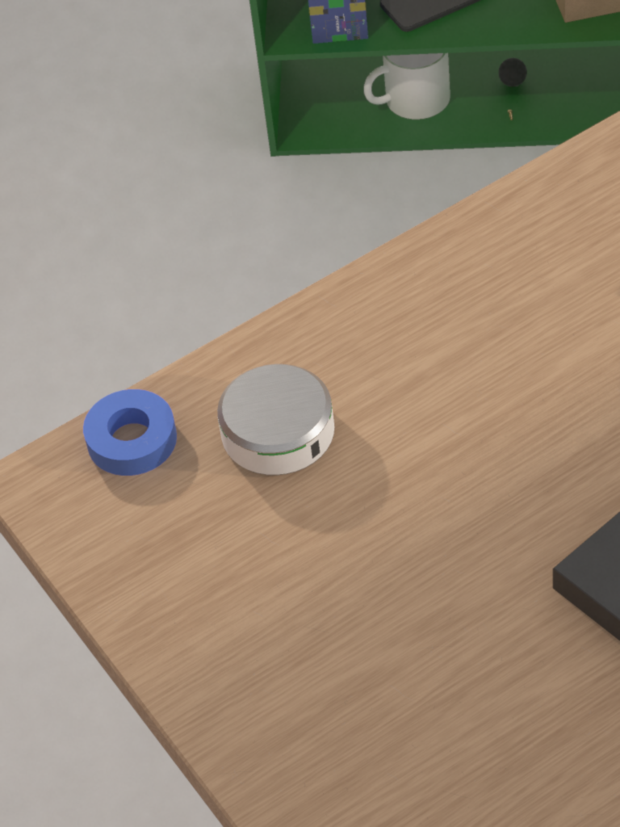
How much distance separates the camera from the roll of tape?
5.5 feet.

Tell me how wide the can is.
0.3 feet.

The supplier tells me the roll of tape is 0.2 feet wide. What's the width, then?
0.2 feet.

